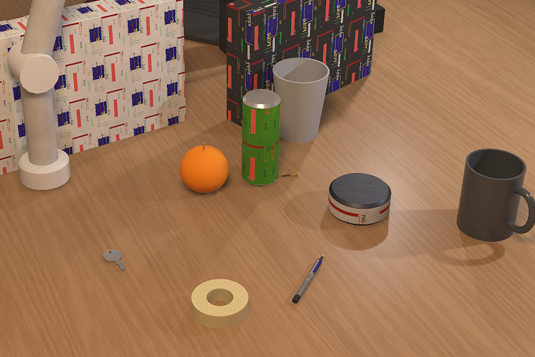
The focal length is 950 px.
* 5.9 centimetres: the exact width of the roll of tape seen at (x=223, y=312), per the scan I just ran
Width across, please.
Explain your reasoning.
Real size: about 5.9 cm (your figure)
No estimate is needed, so the answer is 5.9 cm.
